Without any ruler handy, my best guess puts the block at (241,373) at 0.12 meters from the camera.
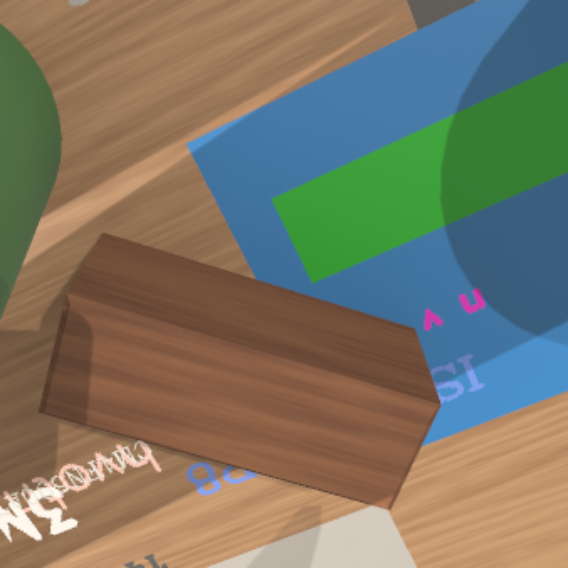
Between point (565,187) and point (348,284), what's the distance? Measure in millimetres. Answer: 48 mm
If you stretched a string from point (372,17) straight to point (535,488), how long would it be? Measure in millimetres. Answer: 114 mm
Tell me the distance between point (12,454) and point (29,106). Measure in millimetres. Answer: 91 mm
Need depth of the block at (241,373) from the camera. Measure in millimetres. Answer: 148 mm
